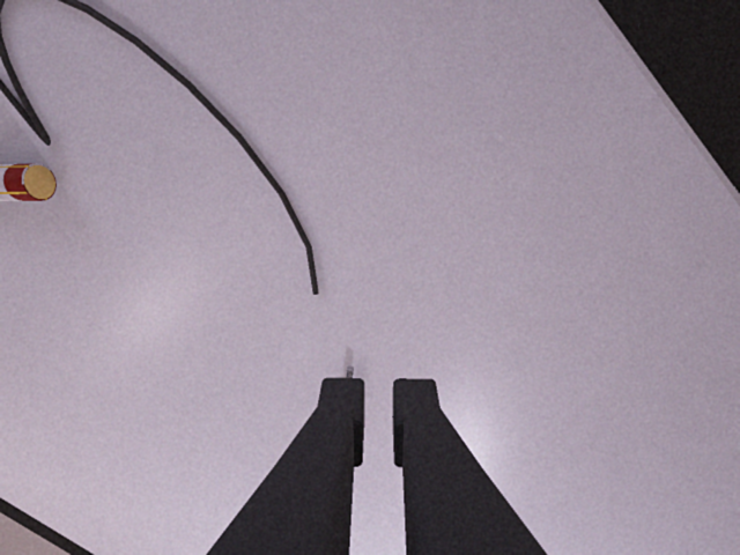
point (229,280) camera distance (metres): 0.258
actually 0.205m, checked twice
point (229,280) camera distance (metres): 0.205
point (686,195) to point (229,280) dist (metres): 0.165
